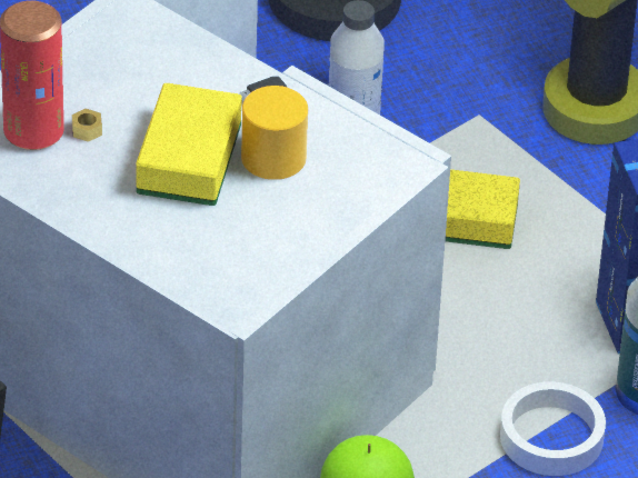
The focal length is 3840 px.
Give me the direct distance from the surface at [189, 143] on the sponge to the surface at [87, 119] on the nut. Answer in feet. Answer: ~0.4 ft
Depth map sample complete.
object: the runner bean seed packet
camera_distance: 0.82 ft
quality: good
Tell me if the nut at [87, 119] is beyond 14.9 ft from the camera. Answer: No
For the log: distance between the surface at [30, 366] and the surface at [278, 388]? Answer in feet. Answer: ~0.9 ft
